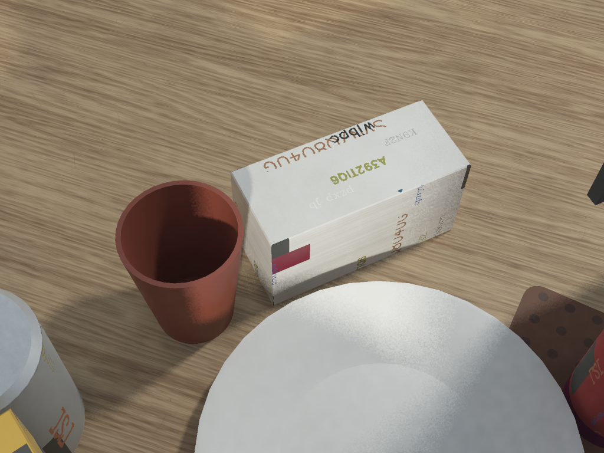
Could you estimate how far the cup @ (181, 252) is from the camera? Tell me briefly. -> Along the camera's viewing axis, the cup @ (181, 252) is 20.5 inches out.
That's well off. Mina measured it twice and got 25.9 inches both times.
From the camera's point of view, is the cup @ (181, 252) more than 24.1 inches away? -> Yes
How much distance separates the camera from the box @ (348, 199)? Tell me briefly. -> The range from the camera to the box @ (348, 199) is 24.5 inches.
